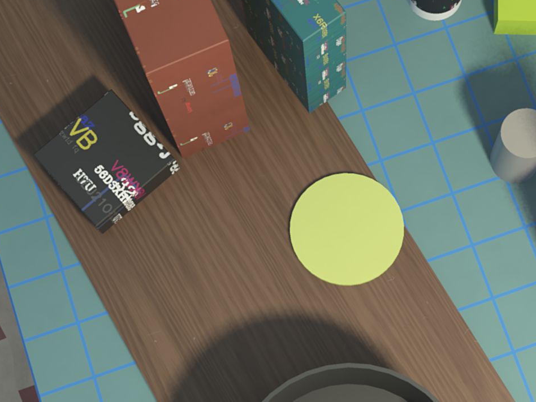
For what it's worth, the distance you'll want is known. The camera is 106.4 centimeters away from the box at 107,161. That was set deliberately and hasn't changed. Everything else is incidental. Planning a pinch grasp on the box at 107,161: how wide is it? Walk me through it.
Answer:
Distance = 106.4 cm (your figure)
Opposite edges: (67, 194), (145, 127)
Size in the image = √((145 − 67)² + (194 − 127)²) = 103 px
Focal length ≈ 1330 px
True size = distance × size in the image / focal length = 106.4 × 103 / 1330 = 8.2 cm
